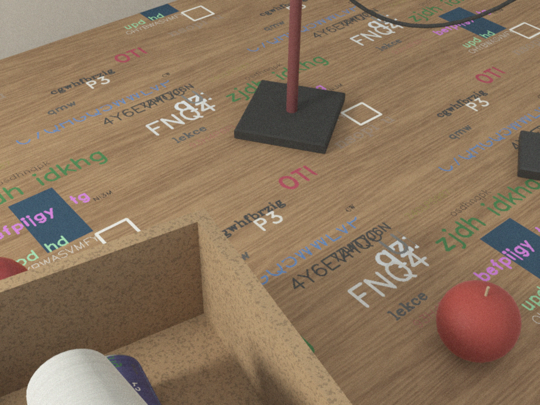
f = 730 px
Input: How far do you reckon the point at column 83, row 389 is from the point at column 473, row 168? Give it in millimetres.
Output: approximately 564 millimeters
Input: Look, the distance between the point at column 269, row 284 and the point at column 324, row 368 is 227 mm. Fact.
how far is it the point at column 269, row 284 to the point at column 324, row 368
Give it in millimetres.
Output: 227 millimeters
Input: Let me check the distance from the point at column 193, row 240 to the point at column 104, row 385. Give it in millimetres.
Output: approximately 181 millimeters
